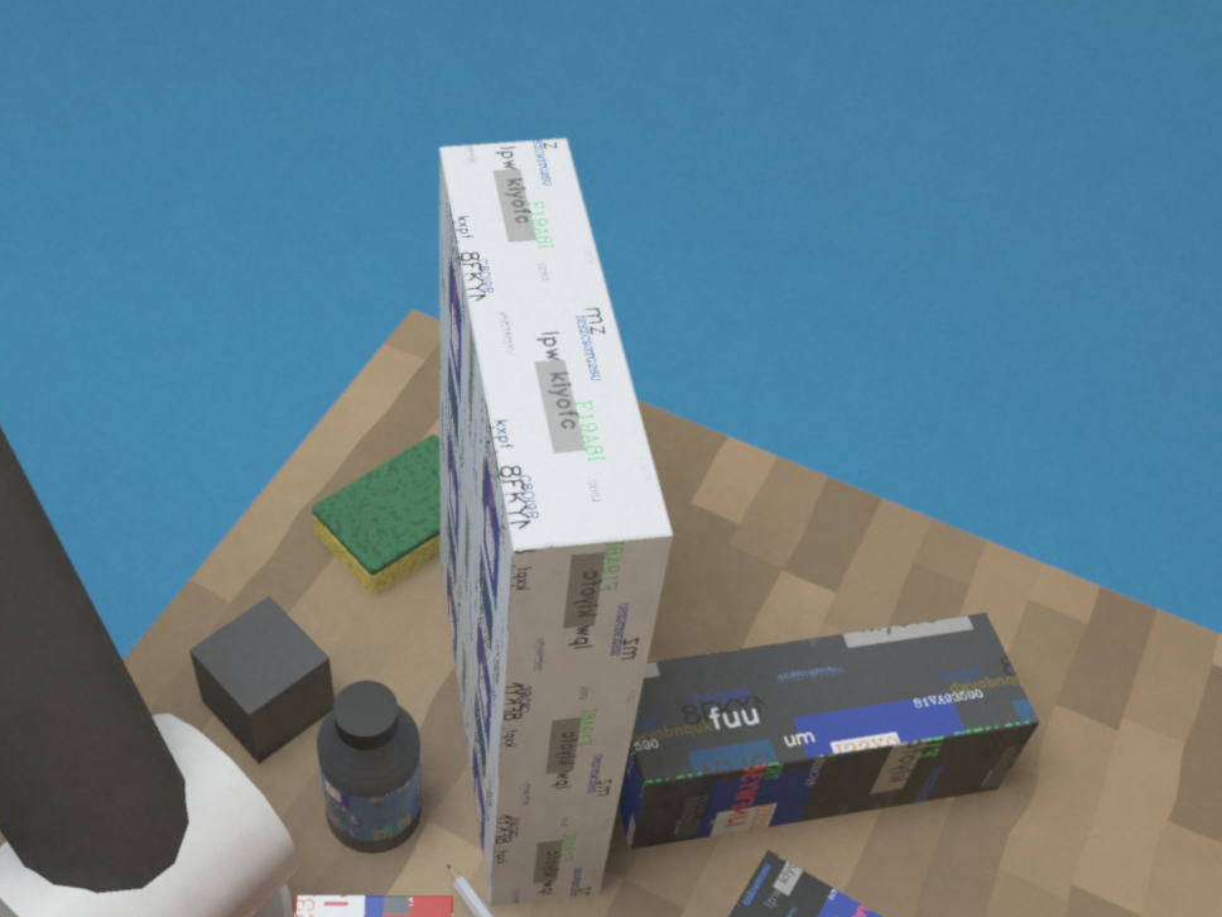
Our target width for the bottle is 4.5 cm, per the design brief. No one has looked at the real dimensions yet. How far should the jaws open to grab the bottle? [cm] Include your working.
Distance ≈ 69.3 cm
Edge pixels: (320, 769), (420, 765)
Span in pixels = √((420 - 320)² + (769 - 765)²) = 100 px
Focal length ≈ 1470 px
True span = distance × span in pixels / focal length = 69.3 × 100 / 1470 = 4.7 cm
